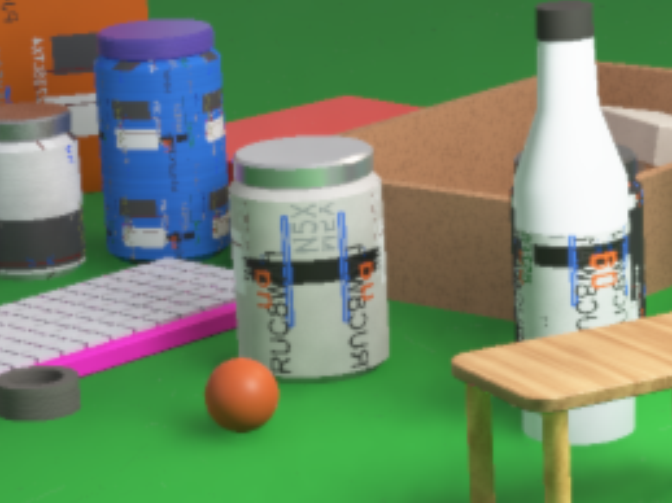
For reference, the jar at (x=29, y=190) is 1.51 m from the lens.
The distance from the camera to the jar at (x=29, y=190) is 1.51 m.
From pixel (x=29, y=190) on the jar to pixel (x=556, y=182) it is 0.38 m.
